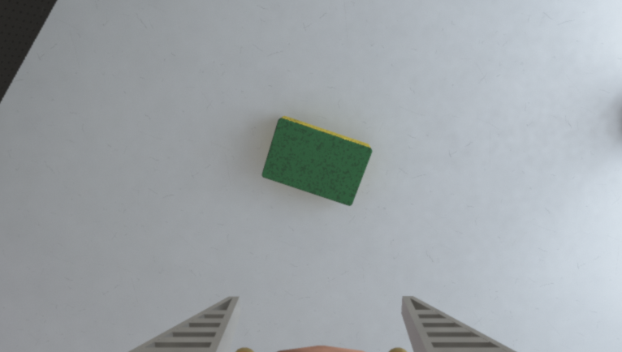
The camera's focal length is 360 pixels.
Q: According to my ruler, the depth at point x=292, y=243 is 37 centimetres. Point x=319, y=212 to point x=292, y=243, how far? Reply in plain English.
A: I get 4.4 centimetres.
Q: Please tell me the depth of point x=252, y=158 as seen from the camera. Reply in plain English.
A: That's 35 centimetres.
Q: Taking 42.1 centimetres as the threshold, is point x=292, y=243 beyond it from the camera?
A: No
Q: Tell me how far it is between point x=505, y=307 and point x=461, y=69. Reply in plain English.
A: Straight line: 24.6 centimetres.
